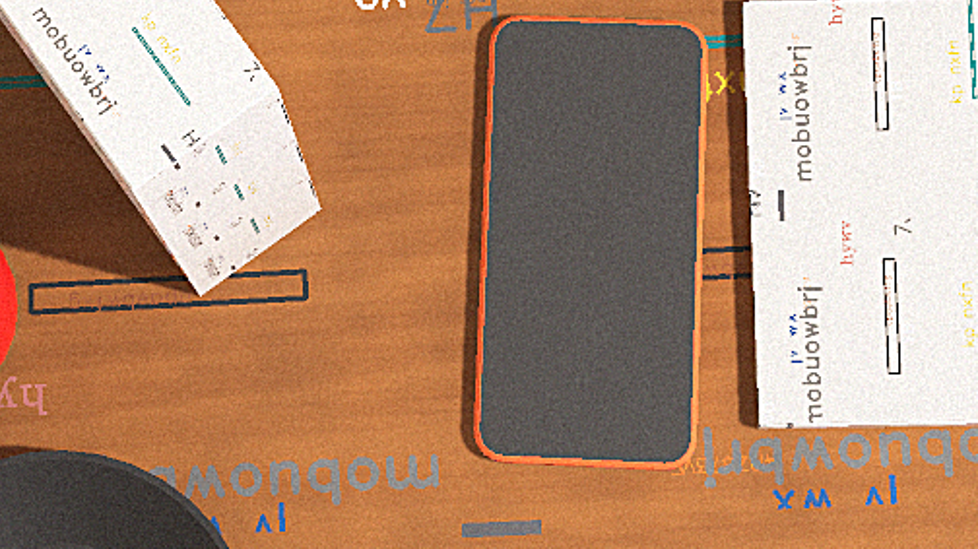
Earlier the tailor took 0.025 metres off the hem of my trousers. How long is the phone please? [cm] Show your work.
Depth ≈ 125.3 cm
Edge pixels: (583, 467), (601, 17)
Size in the image = √((601 - 583)² + (467 - 17)²) = 450 px
Focal length ≈ 3550 px
Physical size = depth × size in the image / focal length = 125.3 × 450 / 3550 = 15.9 cm
